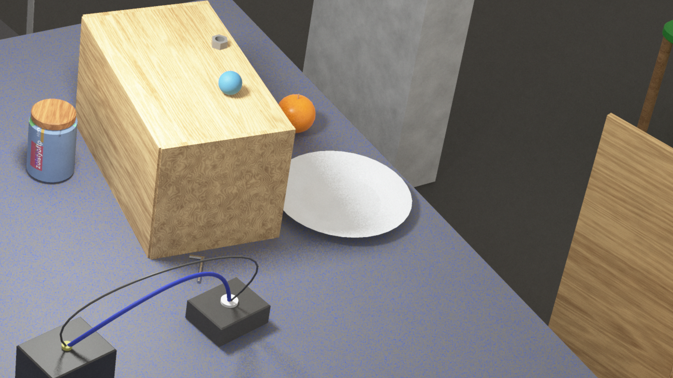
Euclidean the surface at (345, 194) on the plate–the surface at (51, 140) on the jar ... 1.7ft
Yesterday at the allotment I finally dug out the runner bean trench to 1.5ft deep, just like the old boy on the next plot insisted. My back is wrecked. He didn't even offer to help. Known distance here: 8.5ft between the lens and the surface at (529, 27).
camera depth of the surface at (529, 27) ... 8.5ft
